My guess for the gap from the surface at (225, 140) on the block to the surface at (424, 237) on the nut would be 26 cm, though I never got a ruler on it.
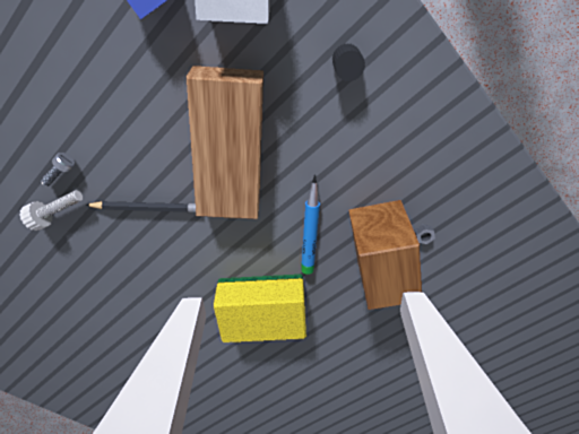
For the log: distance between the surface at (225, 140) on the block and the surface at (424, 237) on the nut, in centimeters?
Approximately 21.1 cm
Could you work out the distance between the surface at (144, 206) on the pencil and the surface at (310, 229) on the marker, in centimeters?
Approximately 14.9 cm
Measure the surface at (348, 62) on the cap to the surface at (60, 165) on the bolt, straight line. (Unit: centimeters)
Approximately 23.9 cm
